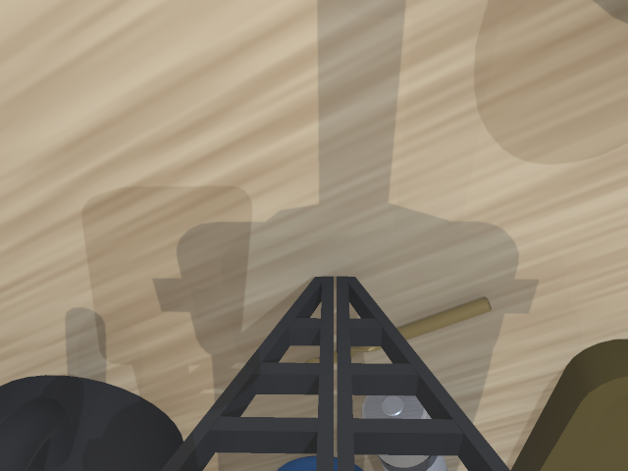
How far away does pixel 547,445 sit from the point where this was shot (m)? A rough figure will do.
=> Approximately 0.16 m.
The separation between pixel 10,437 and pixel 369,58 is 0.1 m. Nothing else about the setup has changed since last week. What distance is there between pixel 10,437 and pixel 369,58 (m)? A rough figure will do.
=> 0.1 m
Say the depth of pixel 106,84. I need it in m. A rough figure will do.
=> Depth: 0.1 m.
